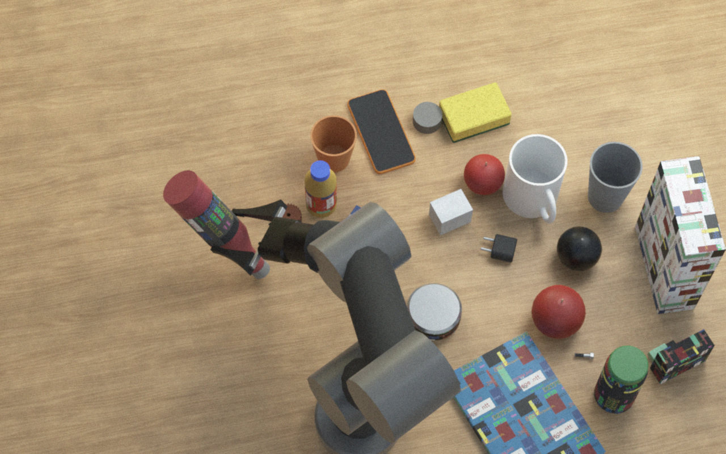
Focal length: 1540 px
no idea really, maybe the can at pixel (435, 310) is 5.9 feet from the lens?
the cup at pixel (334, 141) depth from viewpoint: 8.2 feet.
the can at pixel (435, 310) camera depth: 7.7 feet.
